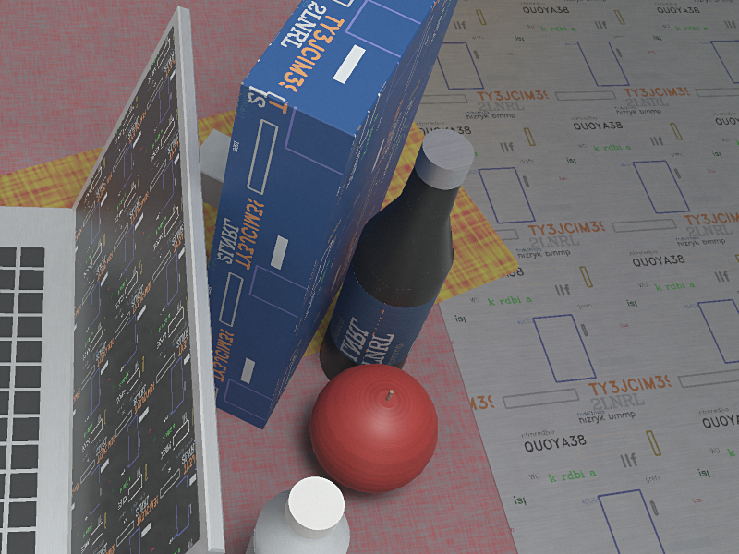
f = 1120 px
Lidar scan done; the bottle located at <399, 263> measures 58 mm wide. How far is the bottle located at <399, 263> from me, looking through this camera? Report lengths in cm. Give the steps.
Physical size = 5.8 cm (your figure)
Edge pixels: (357, 243), (446, 275)
Size in the image = √((446 - 357)² + (275 - 243)²) = 95 px
Depth = focal length · physical size / size in the image = 1120 · 5.8 / 95 = 68.4 cm
